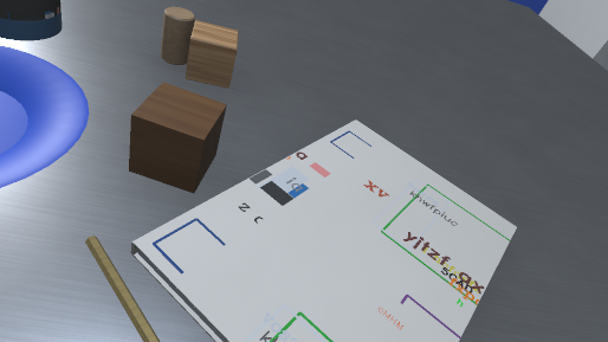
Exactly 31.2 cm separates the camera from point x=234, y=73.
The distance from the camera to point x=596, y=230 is 30 cm.
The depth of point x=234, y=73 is 31.2 cm.
